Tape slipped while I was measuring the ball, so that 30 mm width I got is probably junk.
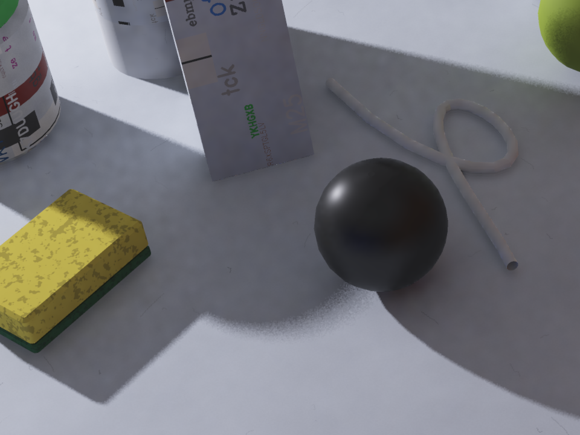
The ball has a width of 65 mm.
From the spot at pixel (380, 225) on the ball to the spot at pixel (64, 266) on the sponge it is 174 mm.
